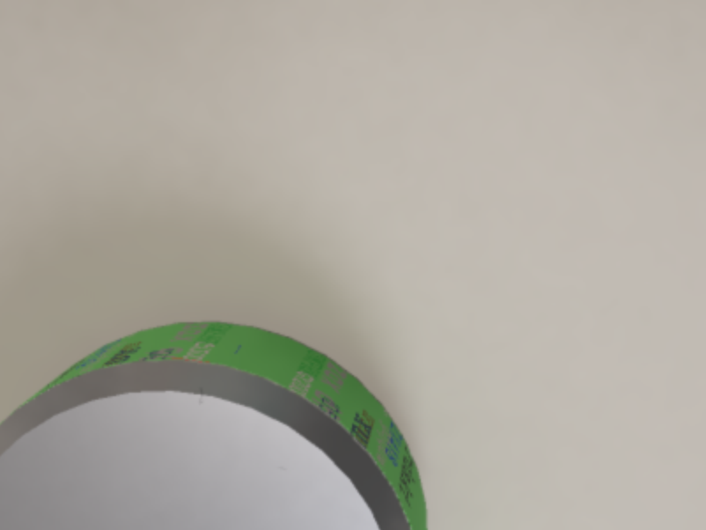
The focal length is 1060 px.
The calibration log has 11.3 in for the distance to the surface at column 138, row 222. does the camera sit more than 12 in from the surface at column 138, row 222 no
